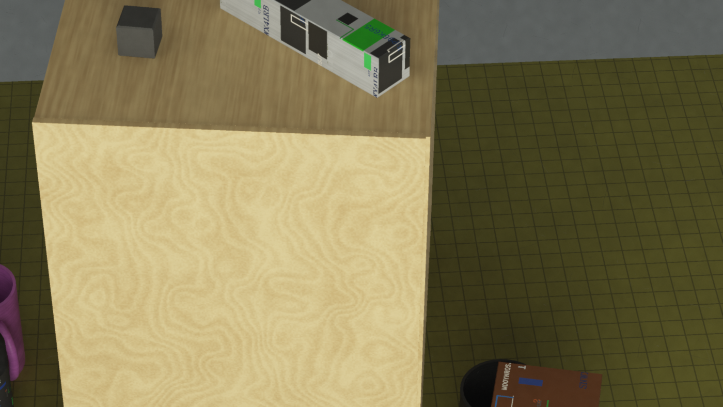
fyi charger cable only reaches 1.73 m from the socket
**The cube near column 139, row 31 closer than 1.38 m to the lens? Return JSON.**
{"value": false}

